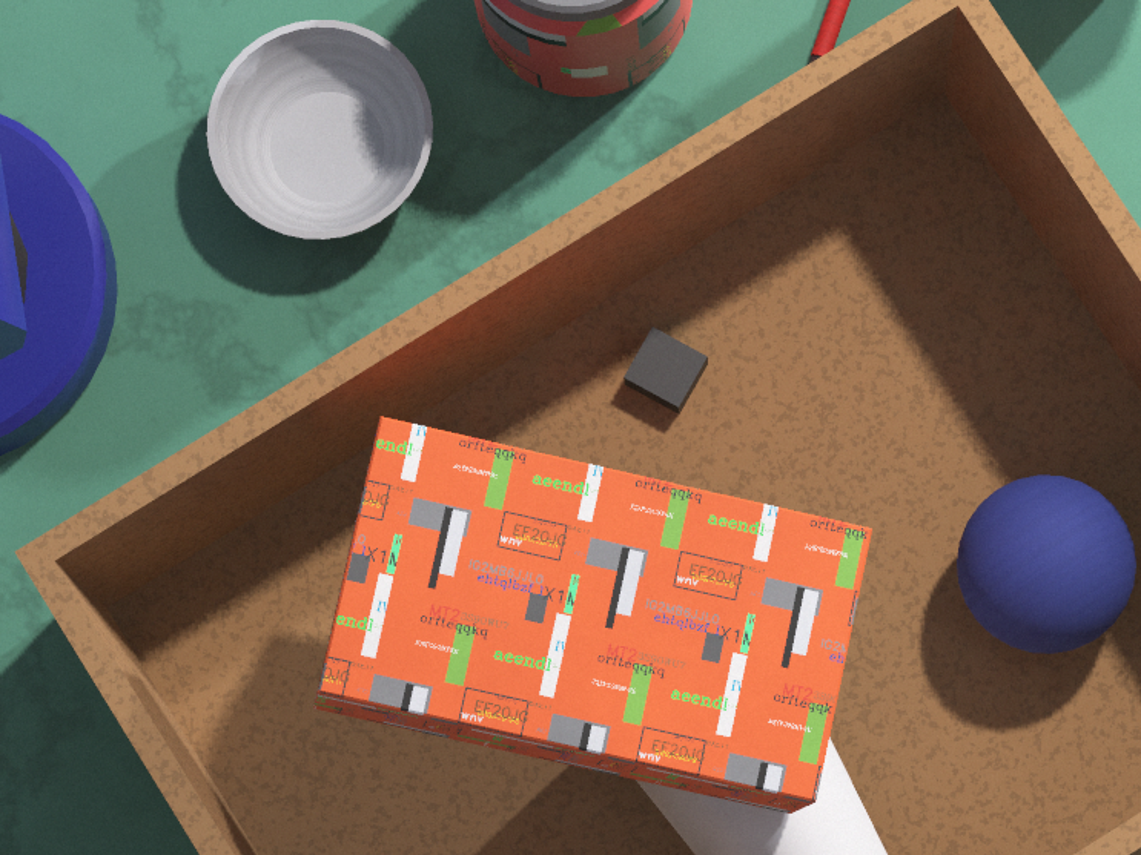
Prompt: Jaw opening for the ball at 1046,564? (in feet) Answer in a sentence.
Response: I'd put it at 0.2 feet.

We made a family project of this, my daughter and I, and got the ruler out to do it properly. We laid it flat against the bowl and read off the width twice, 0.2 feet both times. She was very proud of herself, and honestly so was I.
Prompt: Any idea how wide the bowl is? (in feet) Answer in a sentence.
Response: It's 0.2 feet.

